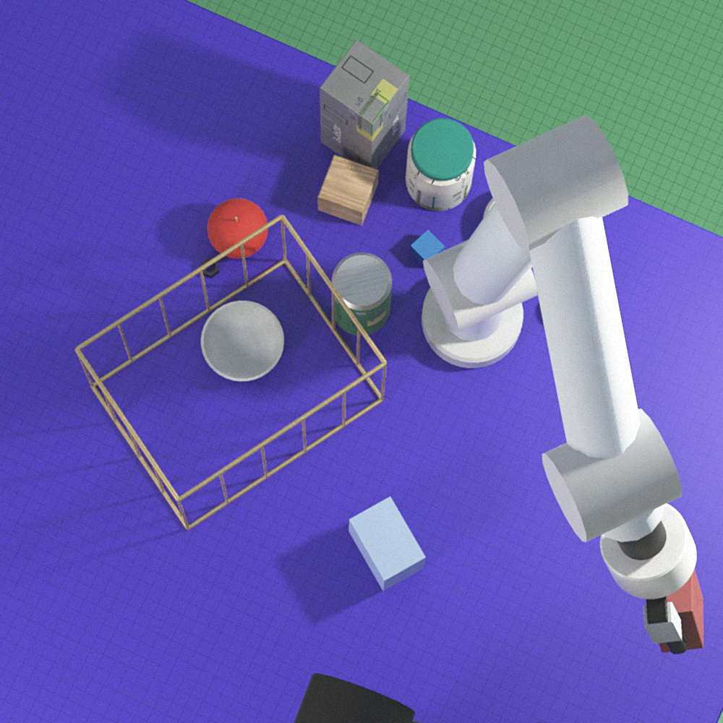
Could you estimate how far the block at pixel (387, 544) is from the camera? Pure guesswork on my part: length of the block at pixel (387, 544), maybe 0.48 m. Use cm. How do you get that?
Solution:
True size ≈ 8.8 cm
Endpoints: (367, 509), (406, 577)
Apparent size = √((406 − 367)² + (577 − 509)²) = 78 px
Focal length ≈ 2560 px
Distance from the camera = focal length × true size ÷ apparent size = 2560 × 8.8 ÷ 78 = 288.8 cm
